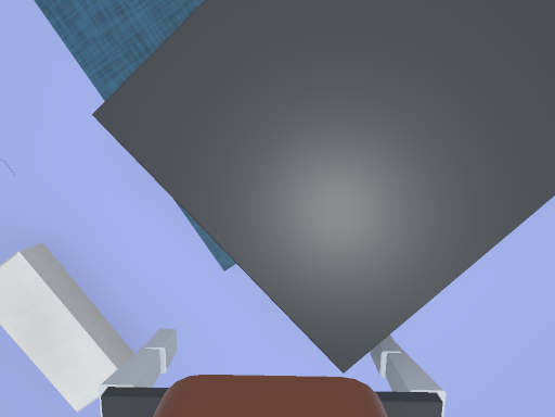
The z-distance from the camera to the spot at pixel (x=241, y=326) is 194 mm.
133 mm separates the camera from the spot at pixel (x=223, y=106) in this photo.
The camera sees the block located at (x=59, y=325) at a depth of 171 mm.
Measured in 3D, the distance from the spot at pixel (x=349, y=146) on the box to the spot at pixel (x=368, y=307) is 70 mm.
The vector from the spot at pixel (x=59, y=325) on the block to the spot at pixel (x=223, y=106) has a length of 141 mm.
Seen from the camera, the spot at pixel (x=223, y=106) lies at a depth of 133 mm.
